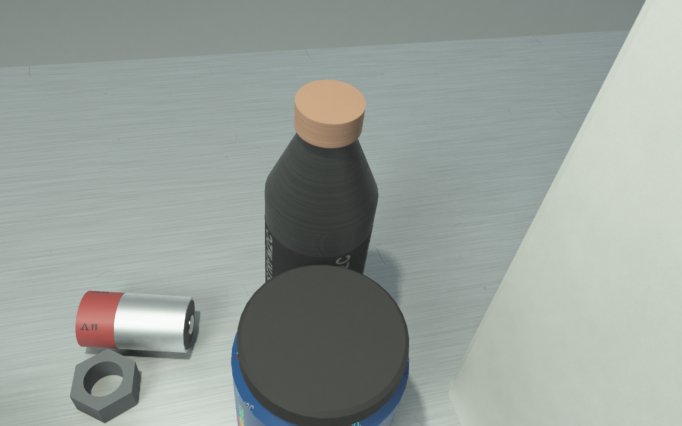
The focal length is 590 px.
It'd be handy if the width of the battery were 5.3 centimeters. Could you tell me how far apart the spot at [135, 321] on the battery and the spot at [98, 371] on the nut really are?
It comes to 3.6 centimeters.
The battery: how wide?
Maybe 3.2 centimeters.
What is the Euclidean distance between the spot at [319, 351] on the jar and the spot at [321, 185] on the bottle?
It comes to 7.1 centimeters.
